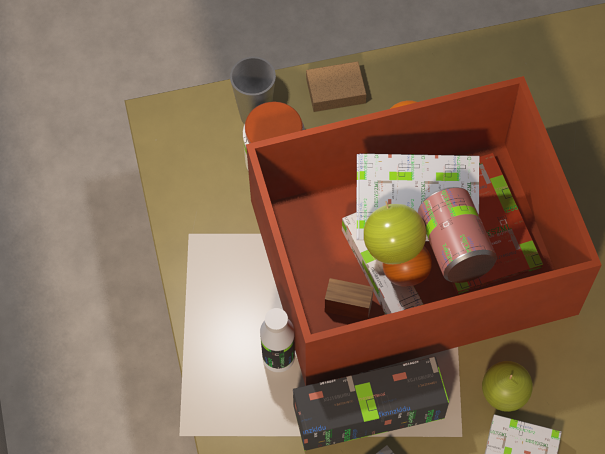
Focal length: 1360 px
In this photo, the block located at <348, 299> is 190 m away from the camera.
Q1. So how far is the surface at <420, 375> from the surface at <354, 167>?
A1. 34 centimeters

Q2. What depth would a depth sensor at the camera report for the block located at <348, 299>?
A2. Roughly 188 centimeters. The 190 m figure must have the wrong number or unit.

